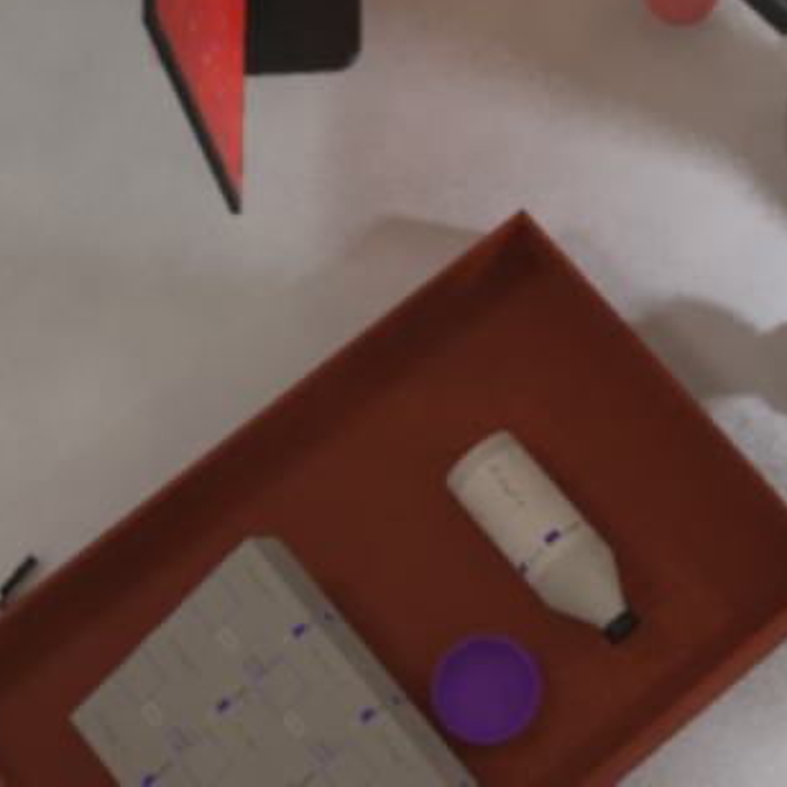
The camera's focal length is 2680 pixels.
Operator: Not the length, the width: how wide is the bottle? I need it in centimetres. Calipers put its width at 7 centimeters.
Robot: 7 centimeters
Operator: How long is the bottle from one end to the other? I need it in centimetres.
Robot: 22 centimeters
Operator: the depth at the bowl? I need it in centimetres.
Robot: 239 centimeters
